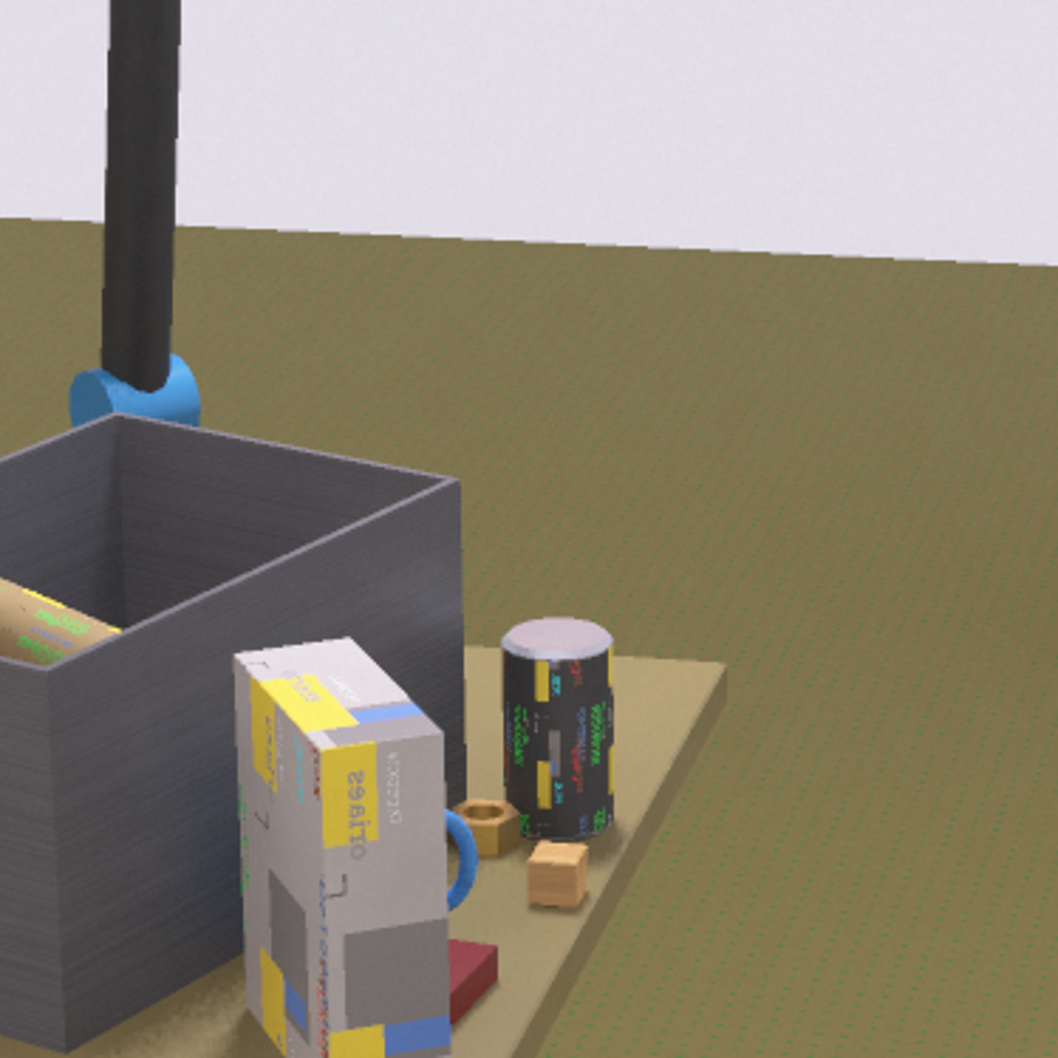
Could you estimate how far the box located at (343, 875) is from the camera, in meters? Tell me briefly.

2.34 m, roughly.

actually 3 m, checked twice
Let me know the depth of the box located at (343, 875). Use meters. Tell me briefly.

It's 3 m, as stated.

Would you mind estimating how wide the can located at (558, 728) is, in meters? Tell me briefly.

0.08 m

